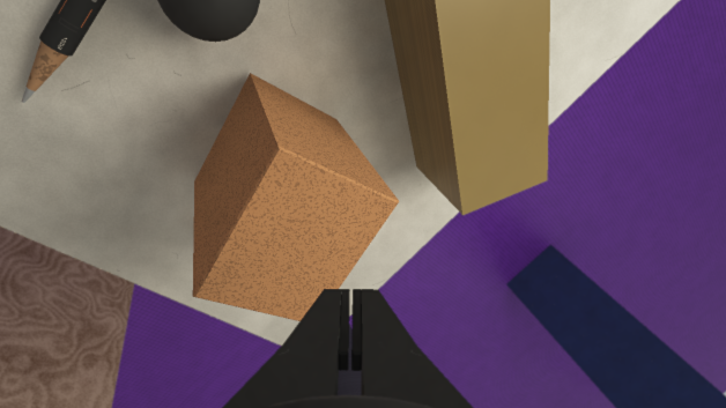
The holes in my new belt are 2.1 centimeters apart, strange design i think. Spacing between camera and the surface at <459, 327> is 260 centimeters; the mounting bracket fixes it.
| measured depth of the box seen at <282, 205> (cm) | 21.9 |
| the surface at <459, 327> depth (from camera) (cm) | 260 |
